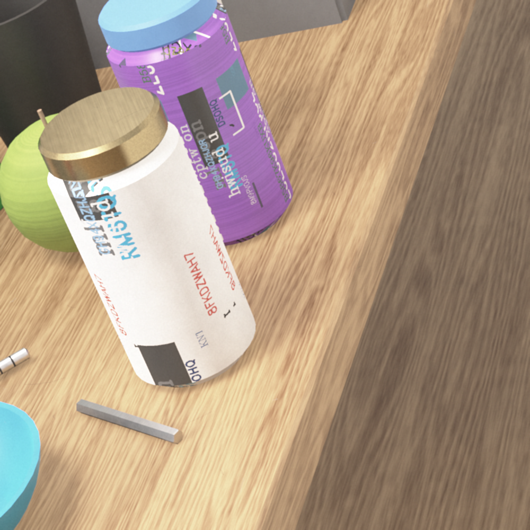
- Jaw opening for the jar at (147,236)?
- Approx. 6.2 cm.
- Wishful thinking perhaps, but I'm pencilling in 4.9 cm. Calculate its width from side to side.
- Approx. 6.2 cm.
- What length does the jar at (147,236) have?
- Approx. 14.4 cm.
